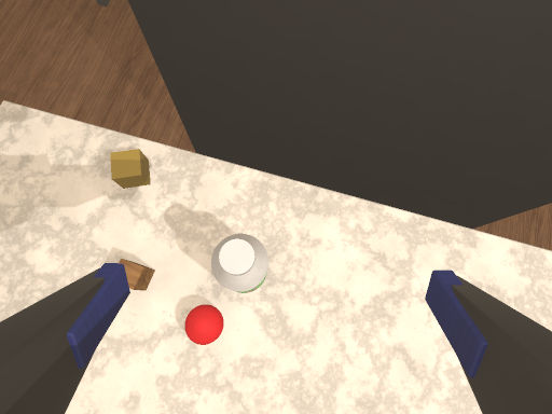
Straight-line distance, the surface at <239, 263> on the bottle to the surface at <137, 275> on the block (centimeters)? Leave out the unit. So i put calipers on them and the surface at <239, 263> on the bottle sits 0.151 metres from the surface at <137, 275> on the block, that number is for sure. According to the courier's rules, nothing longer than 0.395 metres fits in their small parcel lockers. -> 15.1
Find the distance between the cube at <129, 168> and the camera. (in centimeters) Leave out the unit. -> 40
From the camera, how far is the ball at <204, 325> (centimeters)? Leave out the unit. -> 34.9
